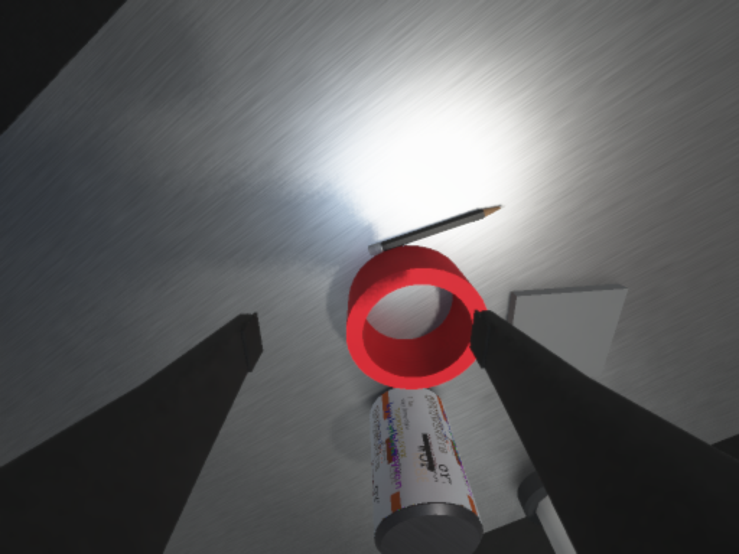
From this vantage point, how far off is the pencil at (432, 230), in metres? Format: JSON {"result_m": 0.219}
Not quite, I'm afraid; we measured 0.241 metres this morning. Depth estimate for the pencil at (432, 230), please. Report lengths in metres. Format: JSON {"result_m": 0.241}
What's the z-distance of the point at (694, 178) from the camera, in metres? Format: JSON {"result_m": 0.239}
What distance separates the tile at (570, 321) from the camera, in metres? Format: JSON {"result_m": 0.277}
